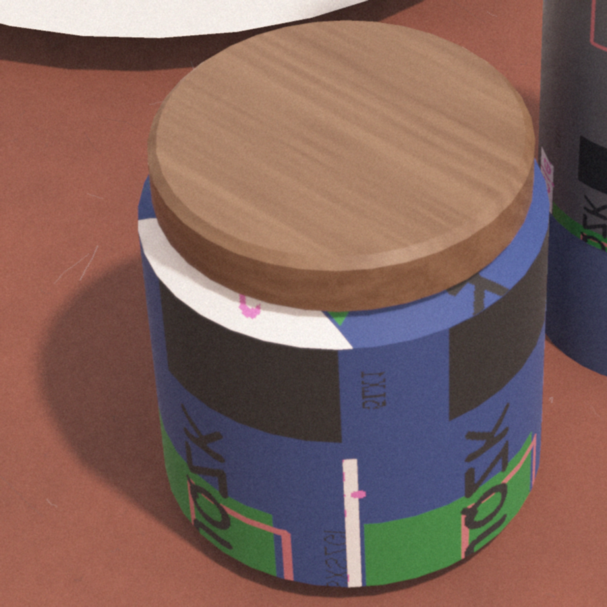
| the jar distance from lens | 19.5 inches |
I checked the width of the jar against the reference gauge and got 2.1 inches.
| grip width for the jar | 2.1 inches |
